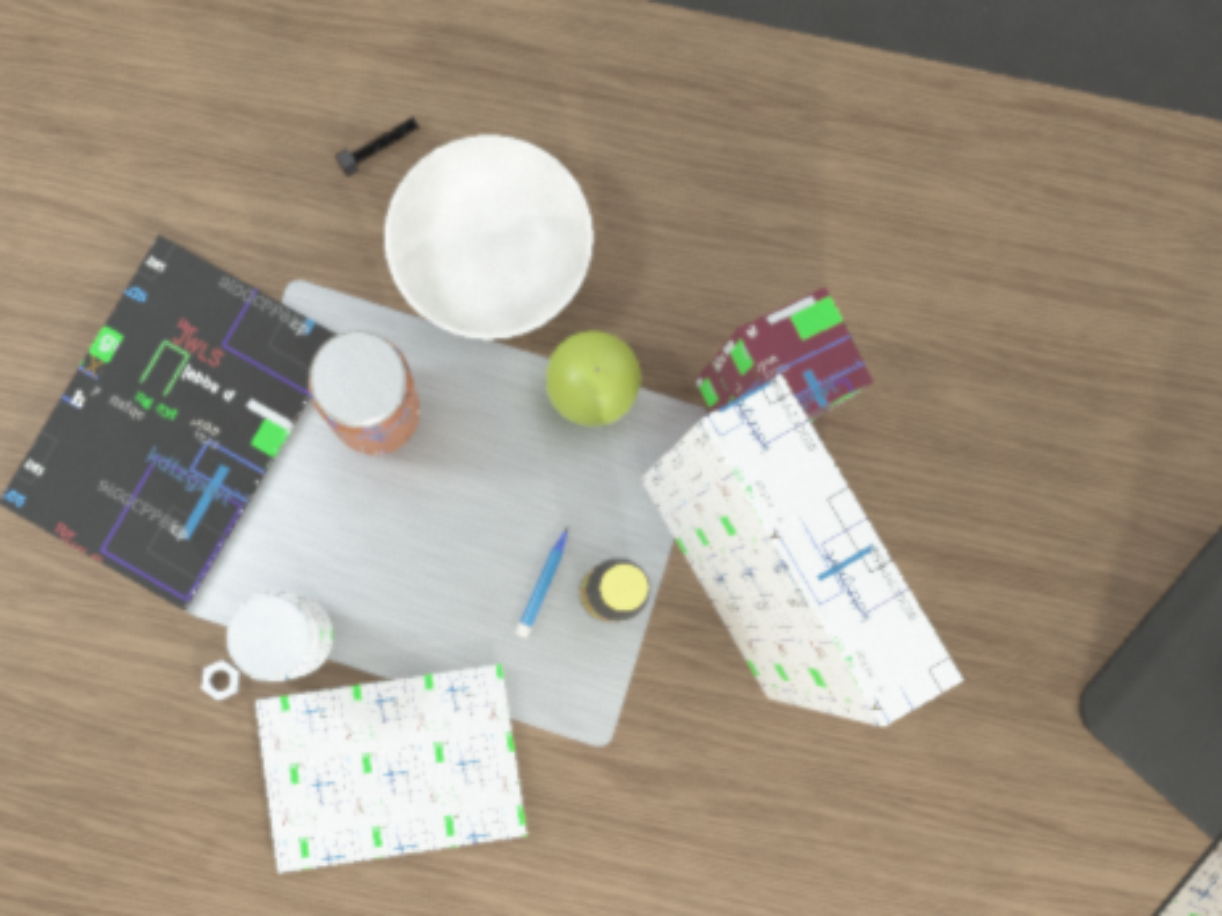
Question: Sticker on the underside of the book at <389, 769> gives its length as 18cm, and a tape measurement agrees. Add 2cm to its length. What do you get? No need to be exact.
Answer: 20cm

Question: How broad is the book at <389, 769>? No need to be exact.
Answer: 12cm

